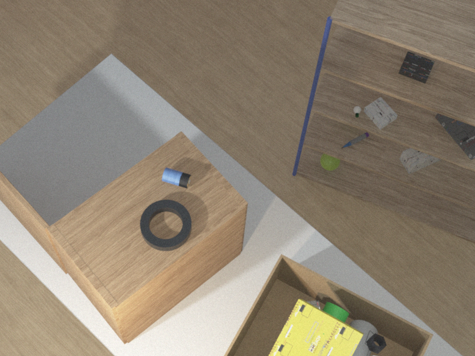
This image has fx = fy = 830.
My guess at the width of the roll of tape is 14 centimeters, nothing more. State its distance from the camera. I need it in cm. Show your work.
Real span ≈ 11.5 cm
Edges: (140, 225), (191, 225)
Span in pixels = 191 - 140 = 51 px
Depth = focal length × real span / span in pixels = 830 × 11.5 / 51 = 187.2 cm
